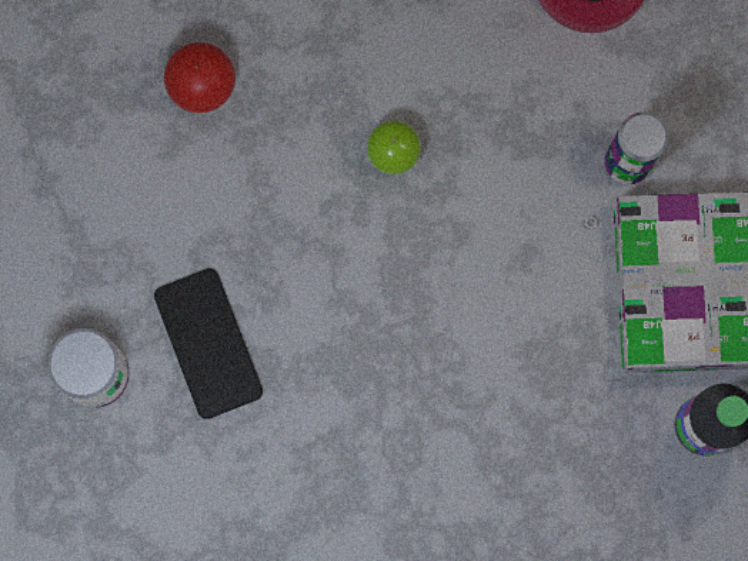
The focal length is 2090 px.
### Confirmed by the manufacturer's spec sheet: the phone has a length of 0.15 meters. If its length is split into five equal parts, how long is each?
0.03 meters

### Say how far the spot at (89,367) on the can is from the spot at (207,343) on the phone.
roughly 0.16 meters

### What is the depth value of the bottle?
roughly 2.09 meters

